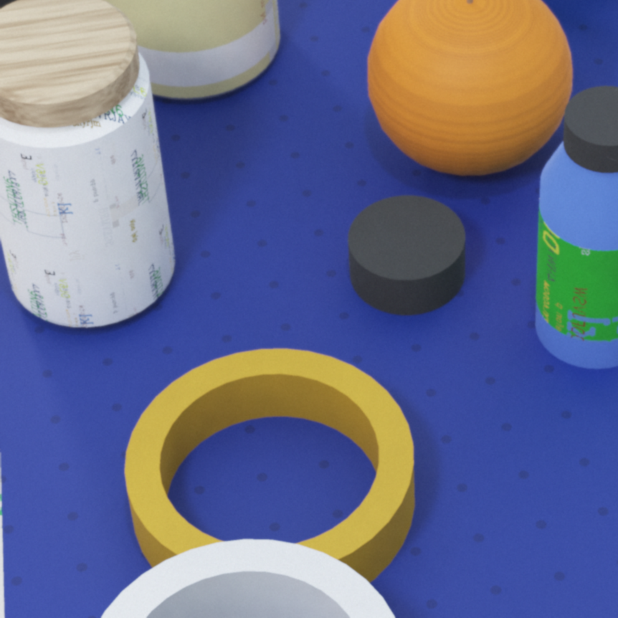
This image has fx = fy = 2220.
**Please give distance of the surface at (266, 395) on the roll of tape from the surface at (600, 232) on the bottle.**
13.5 cm

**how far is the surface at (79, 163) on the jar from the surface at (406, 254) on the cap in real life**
13.4 cm

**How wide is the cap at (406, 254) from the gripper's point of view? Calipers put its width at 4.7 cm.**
4.7 cm

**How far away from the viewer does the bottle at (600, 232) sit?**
82.7 cm

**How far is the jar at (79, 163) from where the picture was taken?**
82.8 cm

